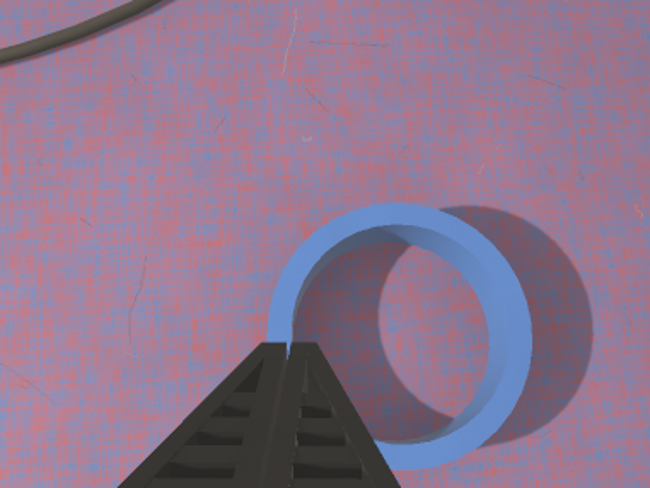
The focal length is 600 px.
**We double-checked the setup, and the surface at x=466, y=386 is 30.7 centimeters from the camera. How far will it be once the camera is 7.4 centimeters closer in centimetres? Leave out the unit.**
23.3

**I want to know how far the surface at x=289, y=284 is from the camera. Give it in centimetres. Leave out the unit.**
28.5

